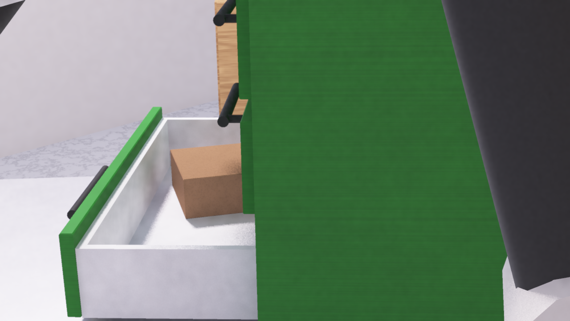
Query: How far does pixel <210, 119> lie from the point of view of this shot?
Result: 107.2 cm
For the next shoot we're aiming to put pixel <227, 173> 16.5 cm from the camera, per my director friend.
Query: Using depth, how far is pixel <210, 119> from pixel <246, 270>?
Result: 39.7 cm
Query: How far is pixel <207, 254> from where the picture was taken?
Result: 70.4 cm
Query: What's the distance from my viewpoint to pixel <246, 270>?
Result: 70.7 cm
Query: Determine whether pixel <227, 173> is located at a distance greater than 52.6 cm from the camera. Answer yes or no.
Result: yes
